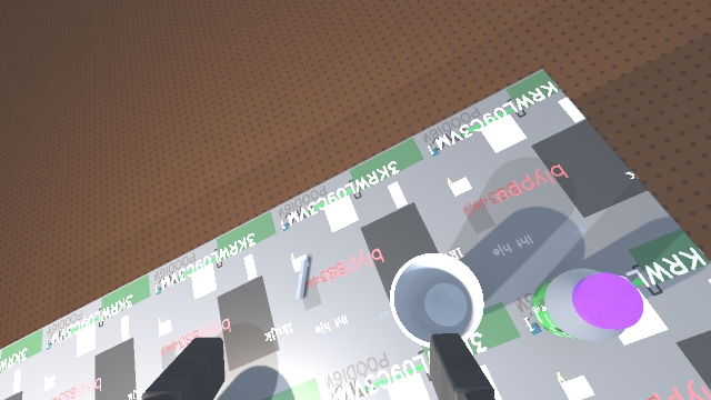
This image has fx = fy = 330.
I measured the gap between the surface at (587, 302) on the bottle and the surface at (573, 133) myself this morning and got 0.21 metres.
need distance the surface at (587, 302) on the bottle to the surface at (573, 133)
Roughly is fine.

0.21 metres

